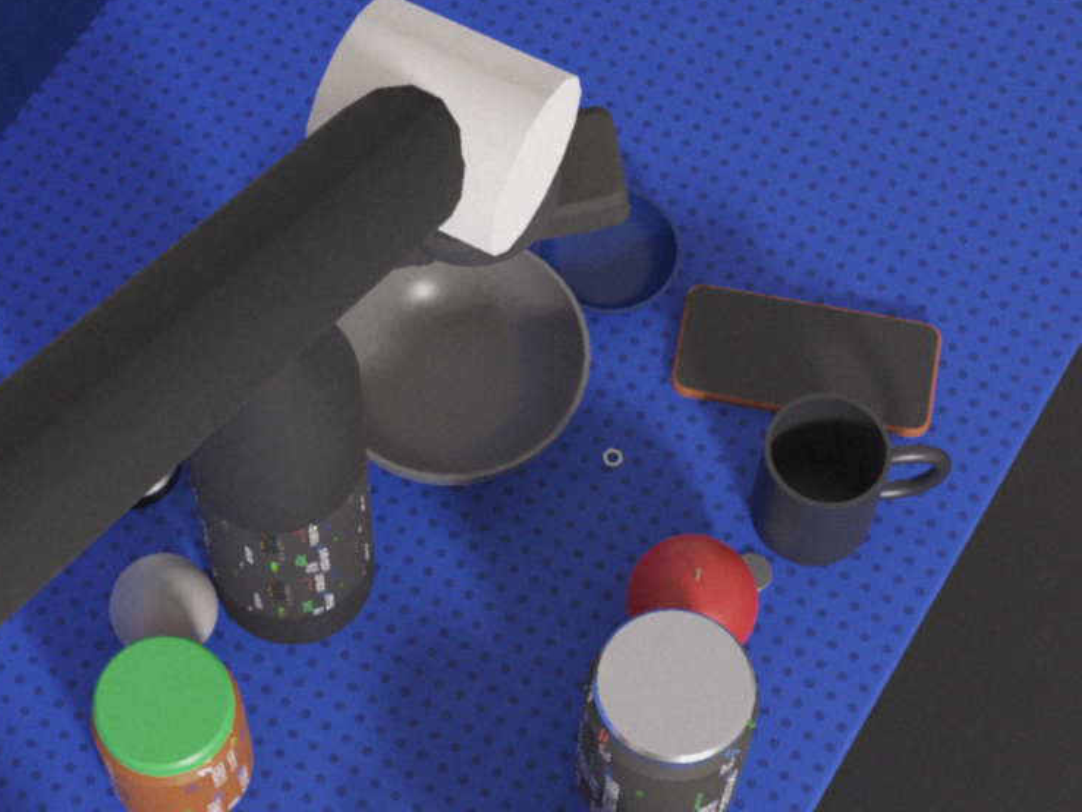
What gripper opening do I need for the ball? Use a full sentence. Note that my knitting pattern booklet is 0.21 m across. The physical width of the ball comes out to 0.05 m.
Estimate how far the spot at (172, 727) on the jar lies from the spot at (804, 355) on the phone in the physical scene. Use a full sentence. In the real scene, the spot at (804, 355) on the phone and the spot at (172, 727) on the jar are separated by 0.42 m, point to point.
